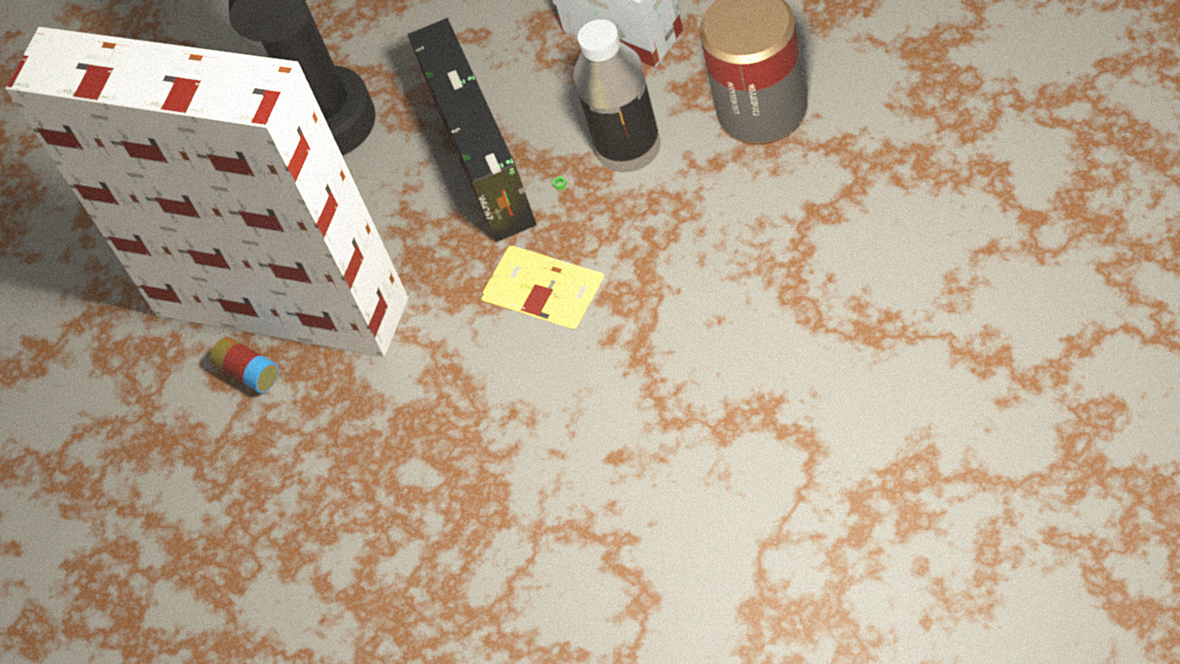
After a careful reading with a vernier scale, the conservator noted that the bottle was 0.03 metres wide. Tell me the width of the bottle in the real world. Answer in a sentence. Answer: The width of the bottle is 0.03 metres.
